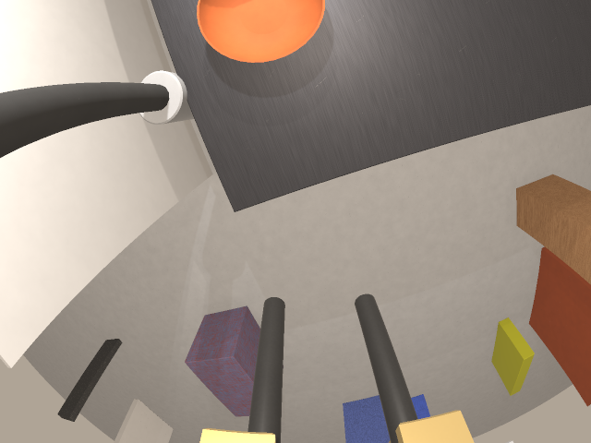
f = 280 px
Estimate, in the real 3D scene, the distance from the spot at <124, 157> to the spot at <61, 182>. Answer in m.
0.26 metres

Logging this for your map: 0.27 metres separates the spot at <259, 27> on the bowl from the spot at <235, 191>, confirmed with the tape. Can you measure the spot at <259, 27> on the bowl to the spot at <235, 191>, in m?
0.27 metres

